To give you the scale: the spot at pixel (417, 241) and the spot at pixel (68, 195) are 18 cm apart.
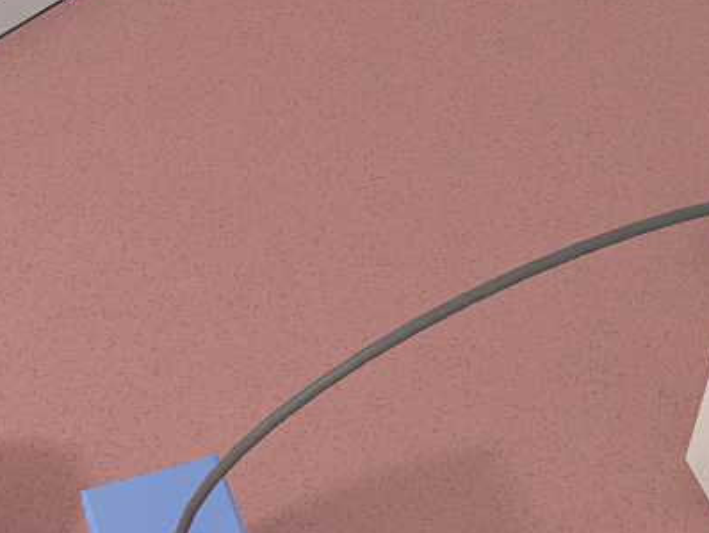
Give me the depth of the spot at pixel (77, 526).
72.8 cm

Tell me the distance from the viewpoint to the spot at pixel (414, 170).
87.5 cm

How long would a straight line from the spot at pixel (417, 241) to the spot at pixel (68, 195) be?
18 cm

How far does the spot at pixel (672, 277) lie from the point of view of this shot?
82.9 cm

